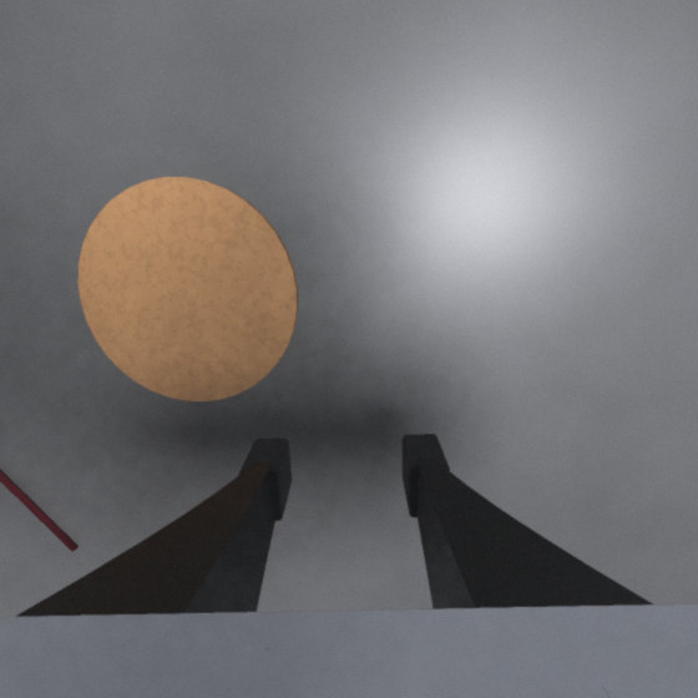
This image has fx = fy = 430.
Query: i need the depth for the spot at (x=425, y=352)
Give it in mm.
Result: 178
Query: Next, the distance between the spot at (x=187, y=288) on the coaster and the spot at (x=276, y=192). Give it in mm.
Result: 53
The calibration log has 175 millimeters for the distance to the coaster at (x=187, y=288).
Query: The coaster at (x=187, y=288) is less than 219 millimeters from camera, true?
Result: Yes.
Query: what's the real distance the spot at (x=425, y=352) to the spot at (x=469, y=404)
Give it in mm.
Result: 30
